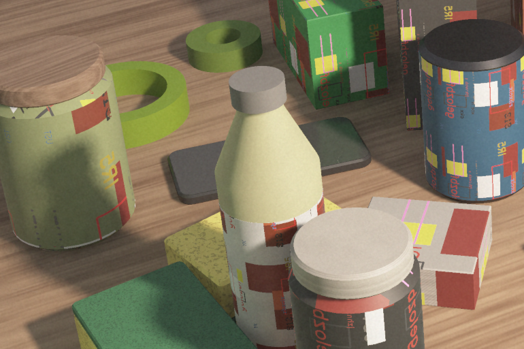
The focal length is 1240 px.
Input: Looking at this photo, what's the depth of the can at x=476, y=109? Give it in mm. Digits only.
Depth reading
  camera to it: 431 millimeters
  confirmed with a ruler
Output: 431
